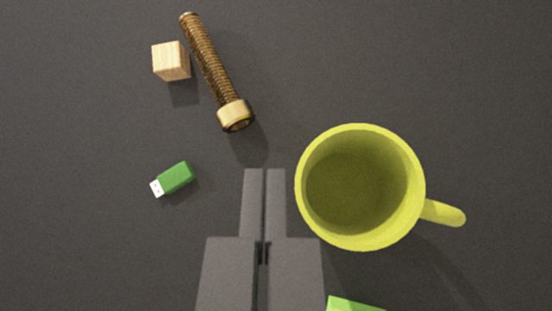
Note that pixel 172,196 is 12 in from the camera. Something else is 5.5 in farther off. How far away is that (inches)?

That comes to 17.5 in.

